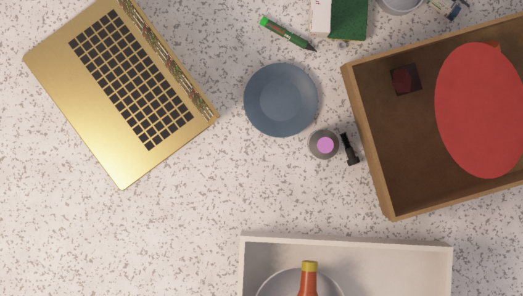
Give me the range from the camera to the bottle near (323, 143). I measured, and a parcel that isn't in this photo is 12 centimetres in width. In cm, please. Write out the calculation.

Actual size ≈ 5.9 cm
Edge pixels: (307, 144), (338, 144)
Size in pixels = 338 − 307 = 31 px
Focal length ≈ 1400 px
Distance = focal length × actual size / size in pixels = 1400 × 5.9 / 31 = 266.5 cm
